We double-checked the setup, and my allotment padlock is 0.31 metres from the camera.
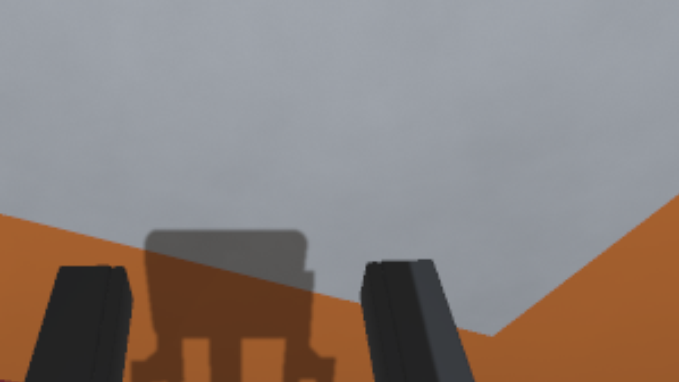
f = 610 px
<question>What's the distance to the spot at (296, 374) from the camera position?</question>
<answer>0.343 metres or so.</answer>
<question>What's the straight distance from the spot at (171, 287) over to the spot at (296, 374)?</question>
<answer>My estimate is 0.102 metres.</answer>
